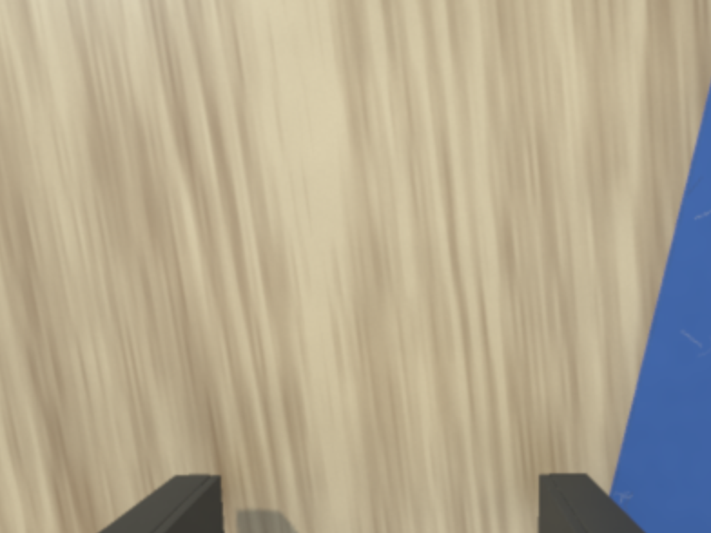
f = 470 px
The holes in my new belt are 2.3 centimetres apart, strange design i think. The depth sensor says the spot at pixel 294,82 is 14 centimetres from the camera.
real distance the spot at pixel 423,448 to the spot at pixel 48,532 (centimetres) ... 12
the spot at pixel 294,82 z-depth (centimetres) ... 14
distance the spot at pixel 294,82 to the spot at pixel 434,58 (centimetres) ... 3.8
